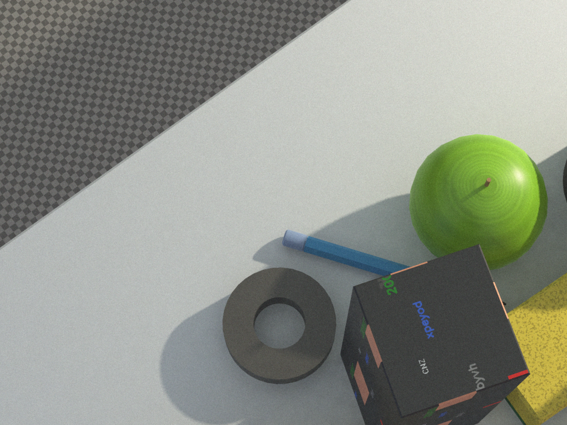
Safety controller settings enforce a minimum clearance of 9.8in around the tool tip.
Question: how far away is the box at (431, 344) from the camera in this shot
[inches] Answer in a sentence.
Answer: In camera coordinates, the box at (431, 344) has a depth of 26in.

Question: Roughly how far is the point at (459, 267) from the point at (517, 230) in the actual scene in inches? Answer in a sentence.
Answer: In the real scene, the point at (459, 267) and the point at (517, 230) are separated by 5.9in, point to point.

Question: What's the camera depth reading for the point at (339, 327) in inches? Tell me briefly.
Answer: The point at (339, 327) sits 34in from the camera.

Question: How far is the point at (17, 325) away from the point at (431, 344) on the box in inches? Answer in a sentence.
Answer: Between the point at (431, 344) on the box and the point at (17, 325), the distance is 12.3in.

